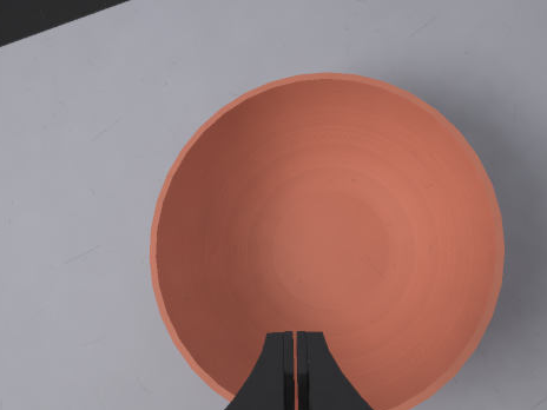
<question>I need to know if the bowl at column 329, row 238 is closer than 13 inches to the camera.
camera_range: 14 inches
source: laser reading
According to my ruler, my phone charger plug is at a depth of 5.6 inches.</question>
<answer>nope</answer>
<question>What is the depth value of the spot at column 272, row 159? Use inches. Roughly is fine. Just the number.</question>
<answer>14</answer>
